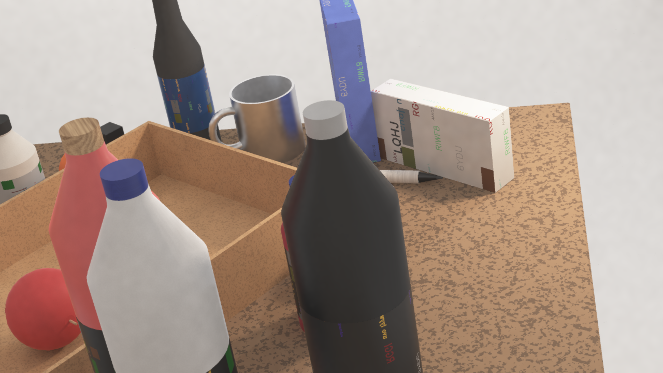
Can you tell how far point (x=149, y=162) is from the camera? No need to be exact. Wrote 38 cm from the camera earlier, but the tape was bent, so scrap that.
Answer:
140 cm
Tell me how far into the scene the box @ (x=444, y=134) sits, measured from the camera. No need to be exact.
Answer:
128 cm
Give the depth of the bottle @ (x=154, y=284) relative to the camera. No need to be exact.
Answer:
78 cm
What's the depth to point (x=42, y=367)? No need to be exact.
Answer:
111 cm
